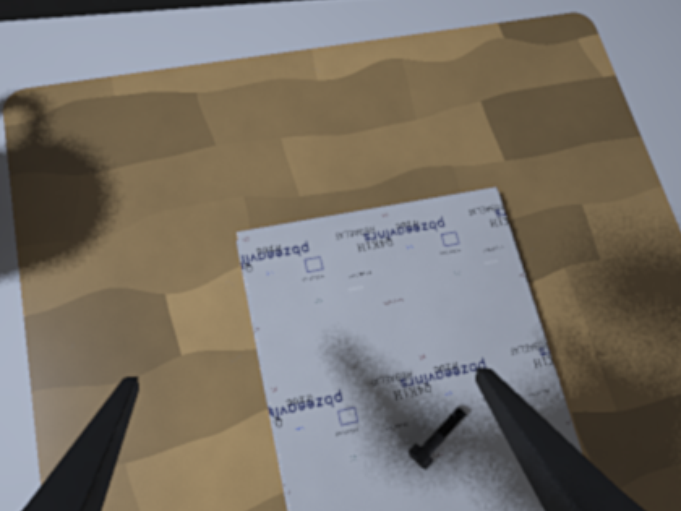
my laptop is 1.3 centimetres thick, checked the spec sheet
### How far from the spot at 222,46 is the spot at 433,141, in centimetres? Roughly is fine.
around 14 centimetres

